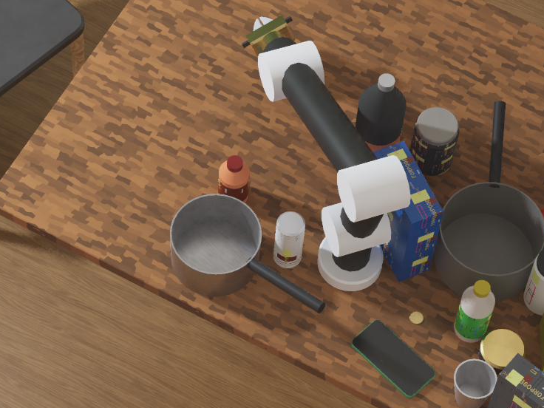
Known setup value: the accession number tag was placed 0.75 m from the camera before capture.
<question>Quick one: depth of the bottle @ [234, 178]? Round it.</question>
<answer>about 3.8 m</answer>
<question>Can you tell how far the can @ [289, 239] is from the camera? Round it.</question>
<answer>about 3.8 m</answer>
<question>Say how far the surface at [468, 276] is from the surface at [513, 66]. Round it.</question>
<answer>about 0.5 m</answer>
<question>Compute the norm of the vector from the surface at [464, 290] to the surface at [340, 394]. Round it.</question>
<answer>about 0.9 m</answer>
